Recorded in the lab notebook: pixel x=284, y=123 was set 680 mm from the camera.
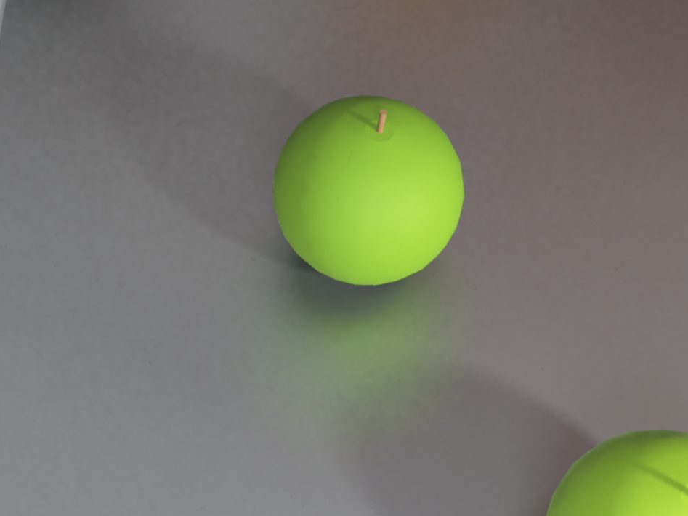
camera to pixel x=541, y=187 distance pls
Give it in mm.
673 mm
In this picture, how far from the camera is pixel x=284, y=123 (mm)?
680 mm
